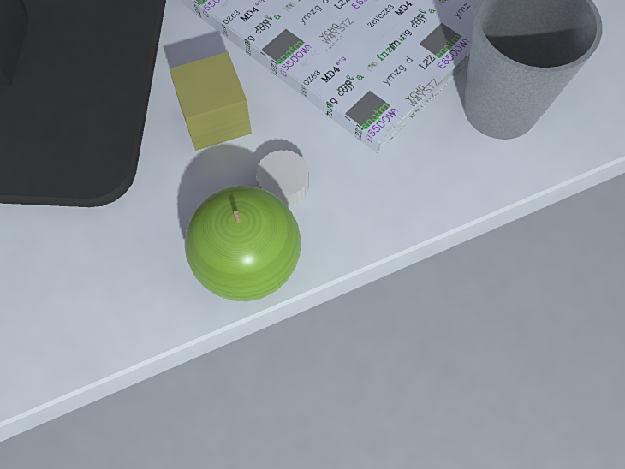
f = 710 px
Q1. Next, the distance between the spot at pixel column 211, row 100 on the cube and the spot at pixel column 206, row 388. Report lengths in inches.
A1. 27.9 inches

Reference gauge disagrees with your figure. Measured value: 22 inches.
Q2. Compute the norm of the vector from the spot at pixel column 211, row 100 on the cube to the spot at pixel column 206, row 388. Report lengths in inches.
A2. 22 inches

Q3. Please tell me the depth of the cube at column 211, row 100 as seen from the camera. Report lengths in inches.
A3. 13.2 inches

